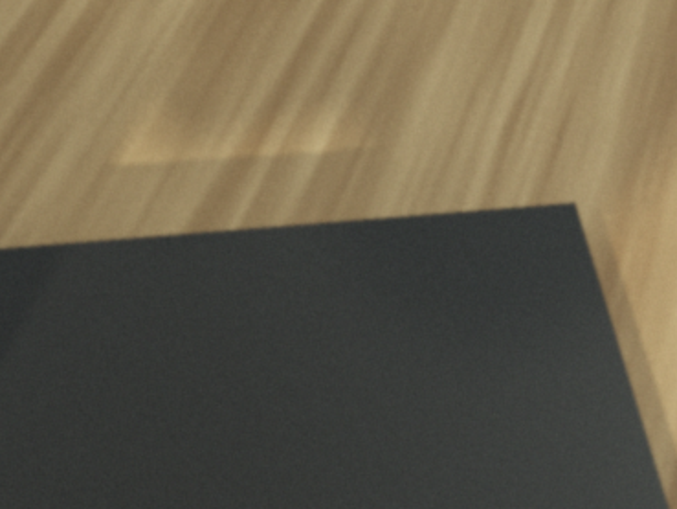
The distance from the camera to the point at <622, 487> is 13.8 centimetres.
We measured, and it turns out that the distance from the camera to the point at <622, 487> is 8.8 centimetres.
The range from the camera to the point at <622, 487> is 8.8 centimetres.
